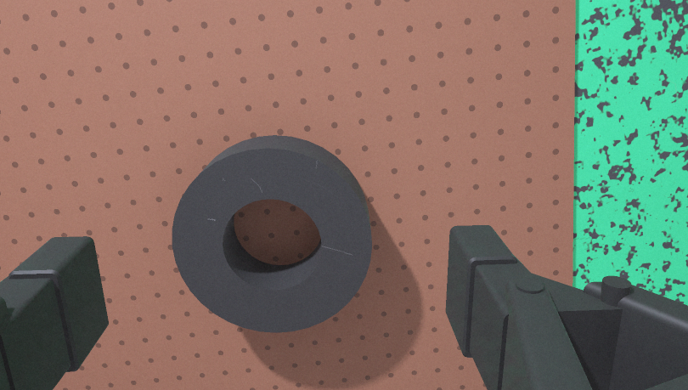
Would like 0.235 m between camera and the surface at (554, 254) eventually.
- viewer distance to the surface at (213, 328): 0.207 m.
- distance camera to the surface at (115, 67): 0.176 m.
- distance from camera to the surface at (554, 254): 0.197 m.
